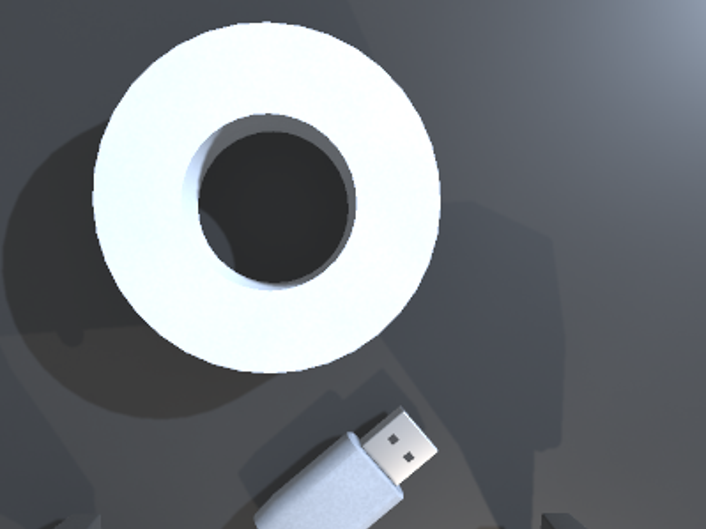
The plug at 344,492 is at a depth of 127 mm.
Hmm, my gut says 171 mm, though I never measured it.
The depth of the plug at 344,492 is 127 mm.
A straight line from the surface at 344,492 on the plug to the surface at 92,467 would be 56 mm long.
